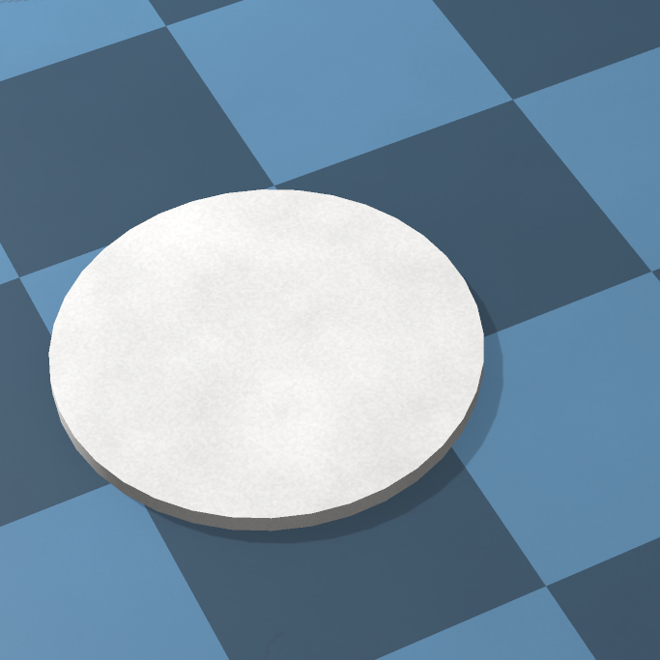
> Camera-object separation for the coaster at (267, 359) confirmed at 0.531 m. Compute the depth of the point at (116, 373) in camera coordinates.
Depth: 0.529 m.
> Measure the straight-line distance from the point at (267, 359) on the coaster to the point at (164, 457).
I get 0.037 m.
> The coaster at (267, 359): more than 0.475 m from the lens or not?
yes
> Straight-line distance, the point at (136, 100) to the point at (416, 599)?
It comes to 0.174 m.
